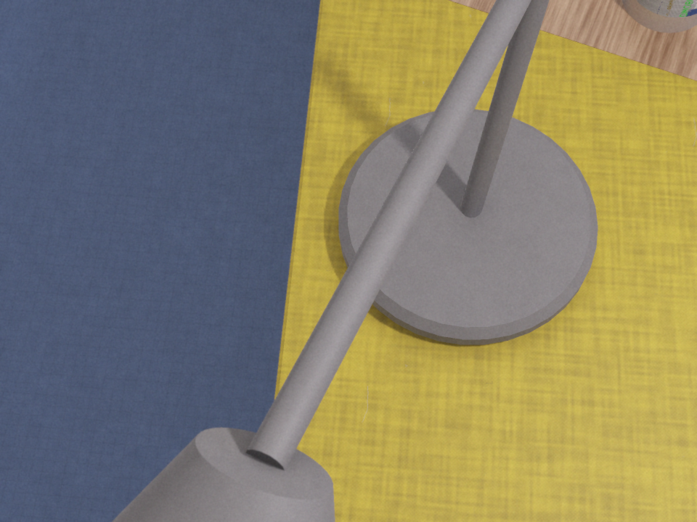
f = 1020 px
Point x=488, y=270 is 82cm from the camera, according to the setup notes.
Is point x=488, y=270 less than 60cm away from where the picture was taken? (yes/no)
no
